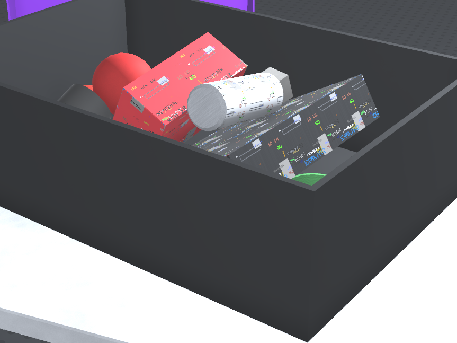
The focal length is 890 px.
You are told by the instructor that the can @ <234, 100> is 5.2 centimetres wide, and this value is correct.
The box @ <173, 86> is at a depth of 105.3 centimetres.
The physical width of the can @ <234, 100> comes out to 5.2 centimetres.
